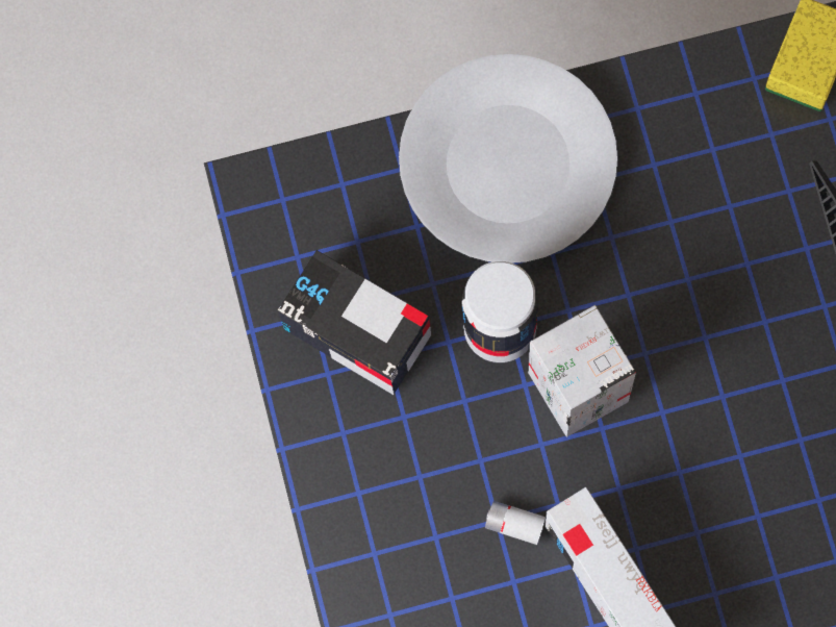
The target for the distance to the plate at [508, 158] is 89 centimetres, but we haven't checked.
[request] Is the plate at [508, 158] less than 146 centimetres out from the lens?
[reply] No
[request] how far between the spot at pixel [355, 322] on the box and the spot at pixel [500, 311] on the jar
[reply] Around 14 centimetres
